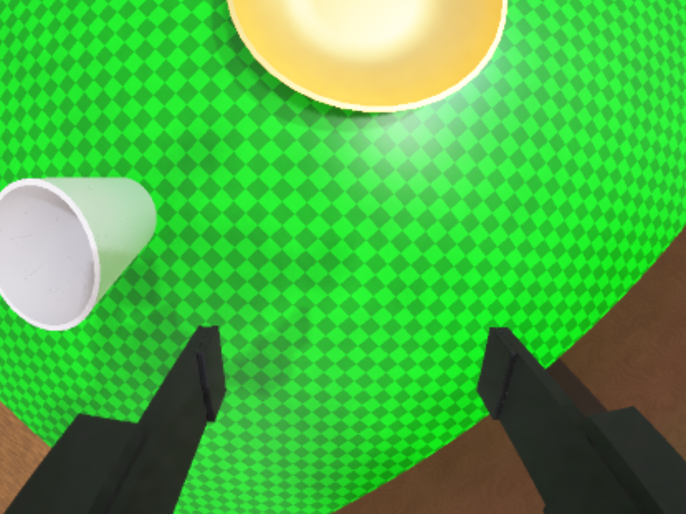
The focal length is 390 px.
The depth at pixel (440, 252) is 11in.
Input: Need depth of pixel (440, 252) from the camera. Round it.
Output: 11in
